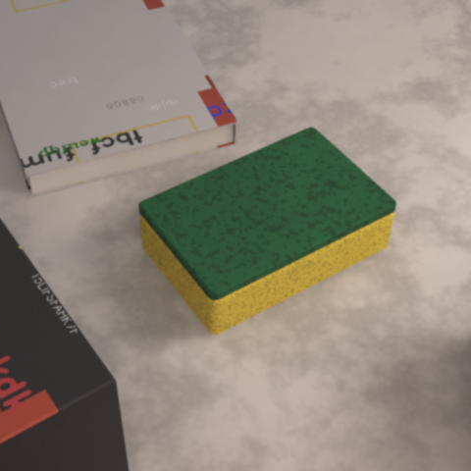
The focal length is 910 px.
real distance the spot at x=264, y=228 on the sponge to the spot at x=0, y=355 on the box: 16.4 cm
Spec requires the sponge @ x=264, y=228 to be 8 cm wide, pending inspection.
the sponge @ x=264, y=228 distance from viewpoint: 42.1 cm
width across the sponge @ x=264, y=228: 7.4 cm
